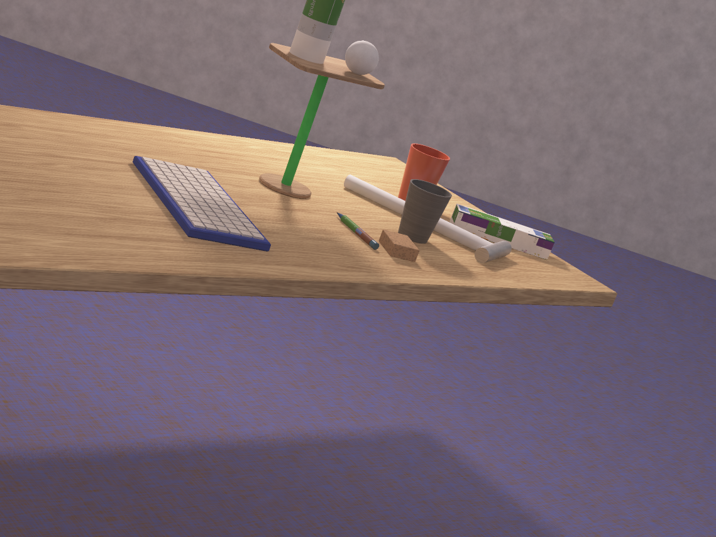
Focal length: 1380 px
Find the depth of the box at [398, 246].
Maybe 2.22 meters.
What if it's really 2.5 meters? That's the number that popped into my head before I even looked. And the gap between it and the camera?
Its depth is about 2.22 meters.
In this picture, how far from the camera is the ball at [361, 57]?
Estimated at 2.29 meters.
